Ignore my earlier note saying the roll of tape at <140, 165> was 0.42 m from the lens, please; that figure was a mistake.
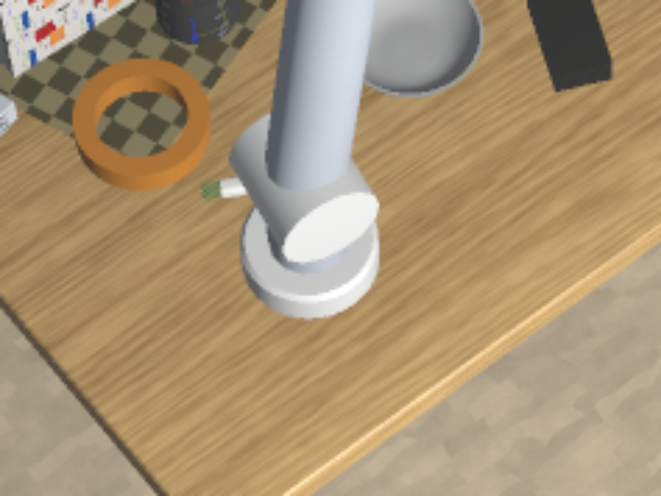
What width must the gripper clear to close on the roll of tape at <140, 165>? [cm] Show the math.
Distance from the camera ~ 307.5 cm
Edge pixels: (73, 124), (210, 124)
Apparent size = 210 - 73 = 137 px
Focal length ~ 3840 px
Real size = distance from the camera * apparent size / focal length = 307.5 * 137 / 3840 = 11.0 cm
